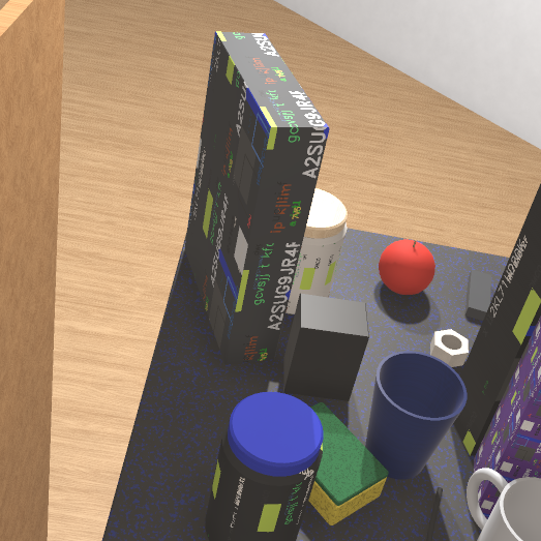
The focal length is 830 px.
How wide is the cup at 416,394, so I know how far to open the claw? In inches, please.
Looks like 3 in.
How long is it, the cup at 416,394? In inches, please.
Probably 4.3 in.
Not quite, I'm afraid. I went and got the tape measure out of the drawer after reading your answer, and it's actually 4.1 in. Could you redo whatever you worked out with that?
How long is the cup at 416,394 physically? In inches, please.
4.1 in end to end.
